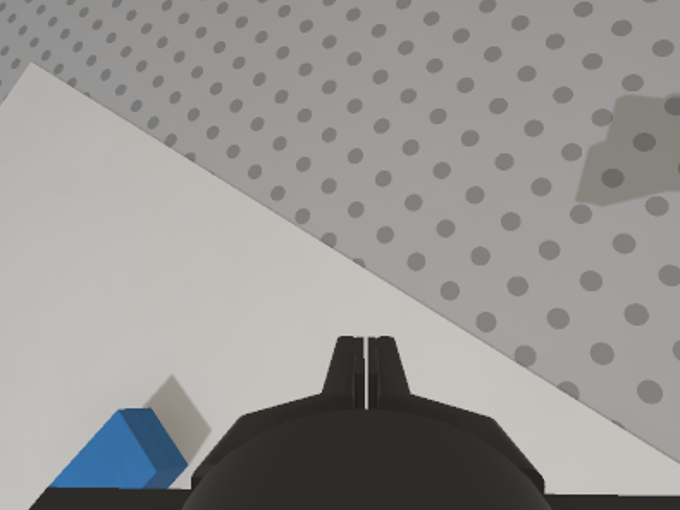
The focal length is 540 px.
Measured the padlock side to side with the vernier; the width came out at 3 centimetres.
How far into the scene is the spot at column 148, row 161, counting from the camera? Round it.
34 centimetres
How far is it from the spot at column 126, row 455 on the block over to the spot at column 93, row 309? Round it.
10 centimetres
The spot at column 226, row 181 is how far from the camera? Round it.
31 centimetres
